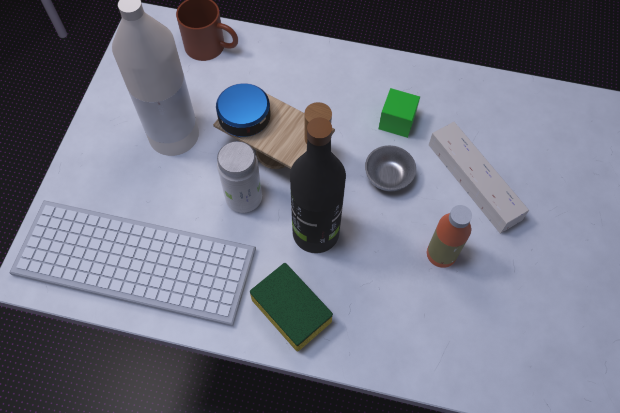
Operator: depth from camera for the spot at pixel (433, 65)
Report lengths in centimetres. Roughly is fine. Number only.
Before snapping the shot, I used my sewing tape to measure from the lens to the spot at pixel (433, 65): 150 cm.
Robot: 150
